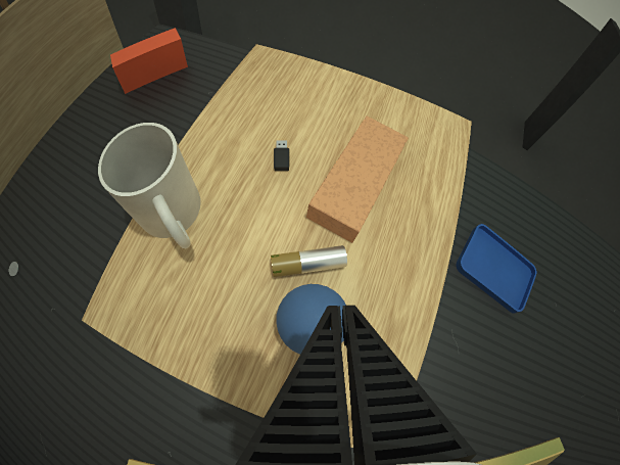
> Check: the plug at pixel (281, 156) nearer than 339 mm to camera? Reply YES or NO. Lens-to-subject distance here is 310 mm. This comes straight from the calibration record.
YES.
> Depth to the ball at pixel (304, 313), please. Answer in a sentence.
It's 215 mm away.
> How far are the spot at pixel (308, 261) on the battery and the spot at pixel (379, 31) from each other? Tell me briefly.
1635 mm
